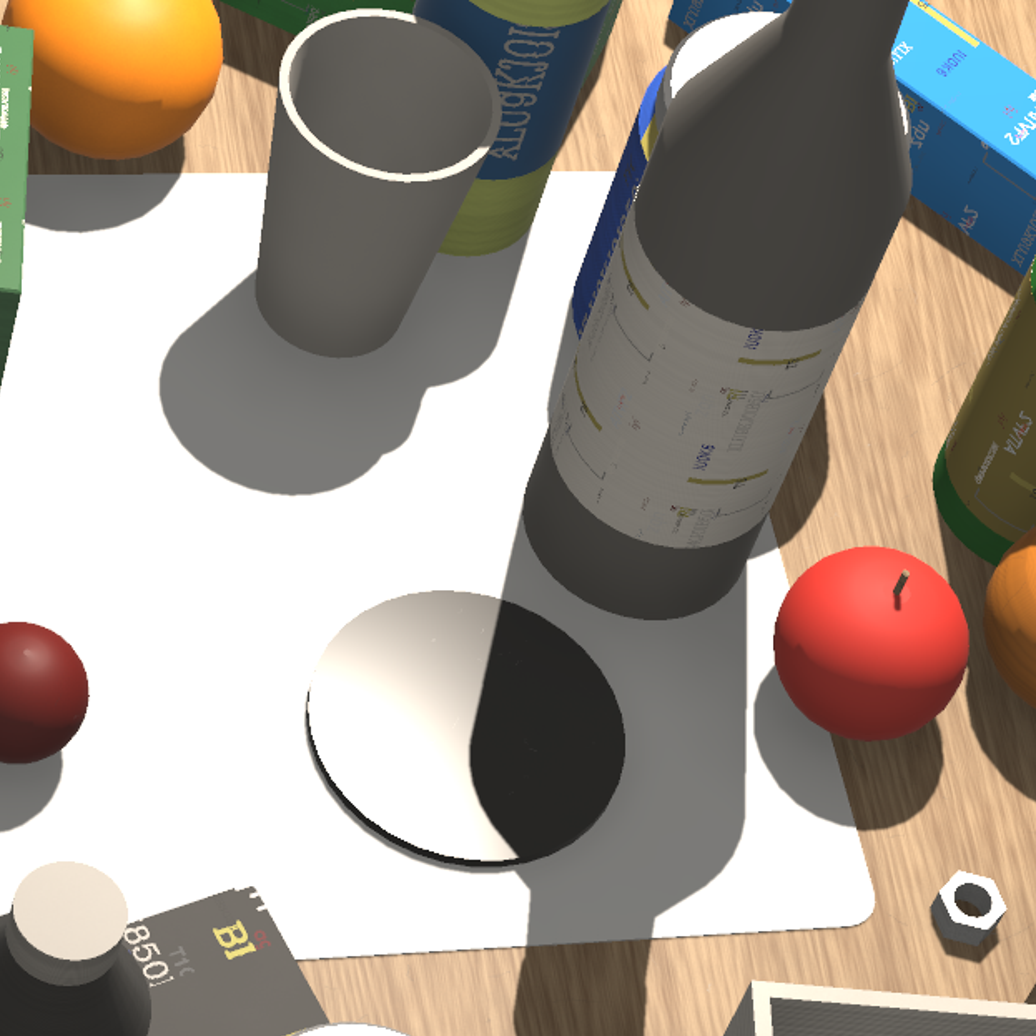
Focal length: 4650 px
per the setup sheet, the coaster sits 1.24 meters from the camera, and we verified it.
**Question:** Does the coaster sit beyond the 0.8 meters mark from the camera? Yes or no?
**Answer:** yes

